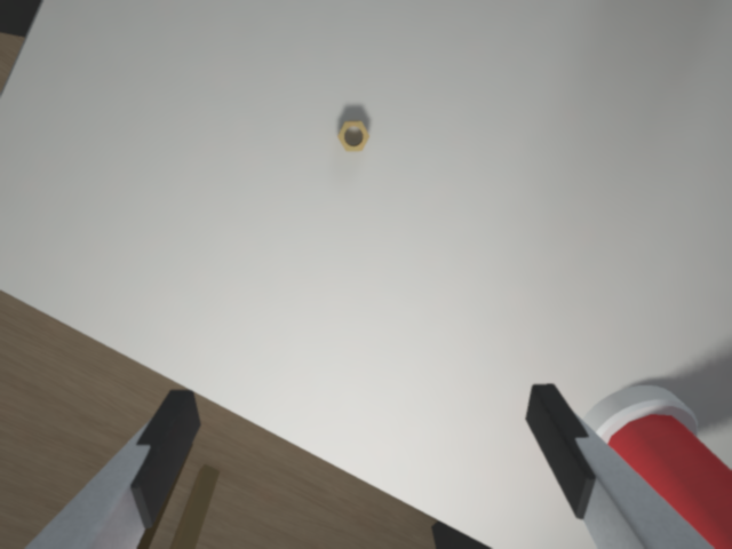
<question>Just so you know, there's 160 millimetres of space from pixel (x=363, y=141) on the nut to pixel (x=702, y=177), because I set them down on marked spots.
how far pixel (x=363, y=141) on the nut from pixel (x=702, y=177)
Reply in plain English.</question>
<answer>160 millimetres, as you mentioned.</answer>
